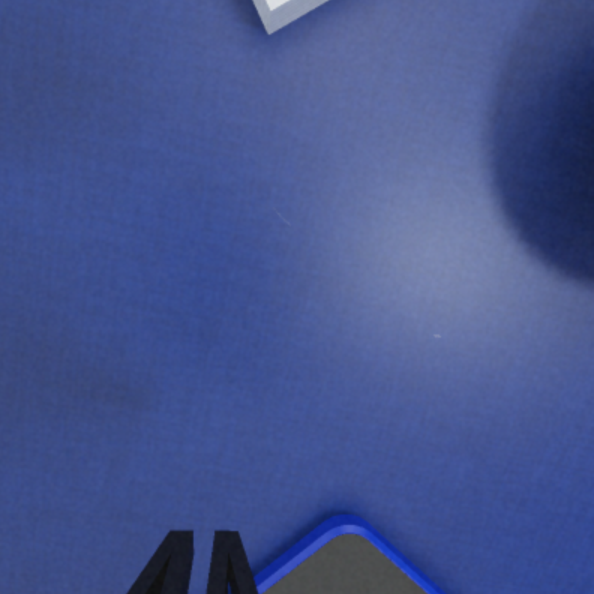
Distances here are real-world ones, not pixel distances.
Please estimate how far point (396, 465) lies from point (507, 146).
Close to 105 millimeters.
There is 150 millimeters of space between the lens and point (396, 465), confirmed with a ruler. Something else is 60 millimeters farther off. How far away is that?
Going by the figure you gave, it's 210 millimeters.
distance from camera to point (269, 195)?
The depth is 124 millimeters.
